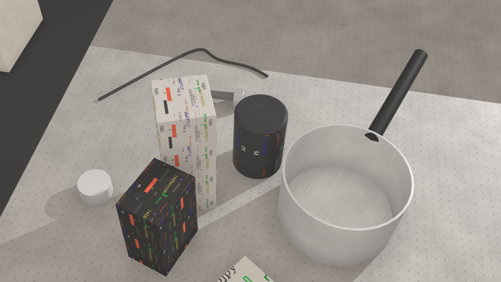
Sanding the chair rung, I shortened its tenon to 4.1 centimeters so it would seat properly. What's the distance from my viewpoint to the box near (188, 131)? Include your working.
Real size: about 6.8 cm
Opposite edges: (159, 147), (216, 140)
Apparent size = sqrt((216 - 159)^2 + (147 - 140)^2) = 57 px
Focal length: about 560 px
Distance = focal length * real size / apparent size = 560 * 6.8 / 57 = 66.8 cm
